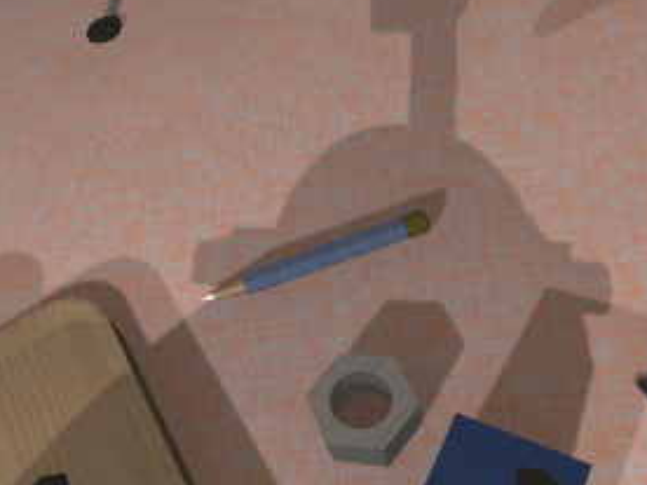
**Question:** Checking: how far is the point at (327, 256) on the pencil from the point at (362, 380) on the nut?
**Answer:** Roughly 6 centimetres

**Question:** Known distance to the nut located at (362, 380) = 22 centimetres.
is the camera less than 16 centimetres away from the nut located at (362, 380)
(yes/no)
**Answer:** No

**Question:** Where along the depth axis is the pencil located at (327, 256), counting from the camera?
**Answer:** Roughly 26 centimetres

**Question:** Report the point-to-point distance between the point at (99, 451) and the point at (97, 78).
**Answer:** Roughly 23 centimetres

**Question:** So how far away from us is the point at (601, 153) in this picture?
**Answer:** Roughly 27 centimetres

